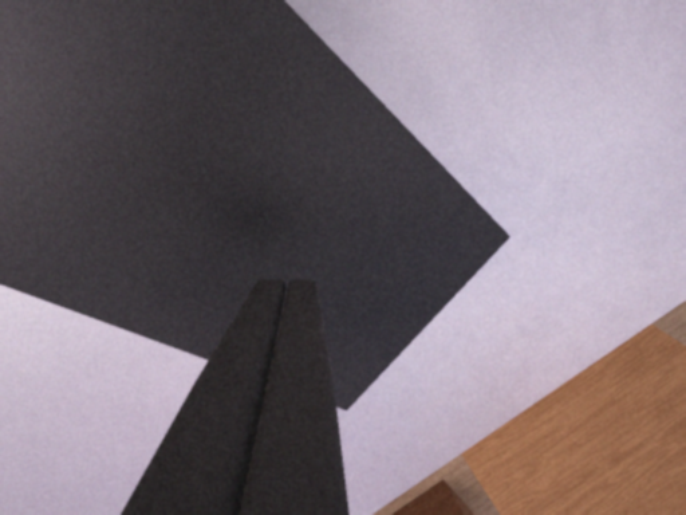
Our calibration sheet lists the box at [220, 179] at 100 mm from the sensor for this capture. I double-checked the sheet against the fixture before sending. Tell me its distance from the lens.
Depth: 100 mm.
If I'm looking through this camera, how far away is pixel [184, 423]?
That's 64 mm.
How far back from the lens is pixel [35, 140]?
The camera is 84 mm from pixel [35, 140].
